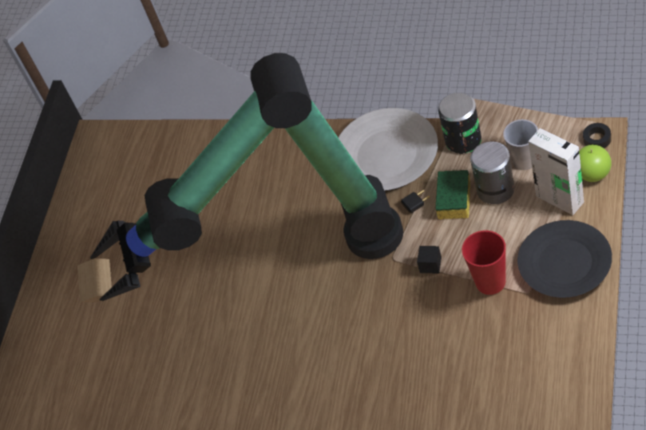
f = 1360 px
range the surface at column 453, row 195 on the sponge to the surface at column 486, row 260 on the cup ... 0.17 m
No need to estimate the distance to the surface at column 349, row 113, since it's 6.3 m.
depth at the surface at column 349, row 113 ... 6.3 m
